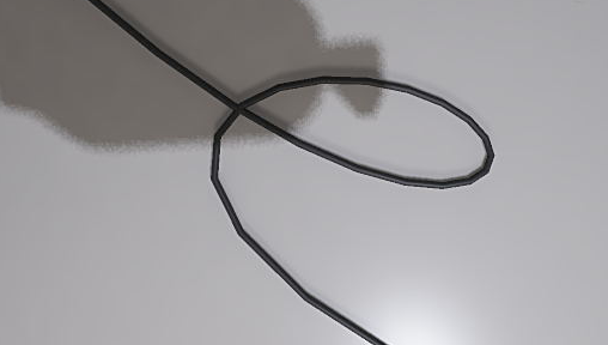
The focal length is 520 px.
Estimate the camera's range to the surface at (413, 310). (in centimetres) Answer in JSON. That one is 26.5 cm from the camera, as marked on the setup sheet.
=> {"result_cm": 26.5}
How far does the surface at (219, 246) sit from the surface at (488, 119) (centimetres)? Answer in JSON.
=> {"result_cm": 15}
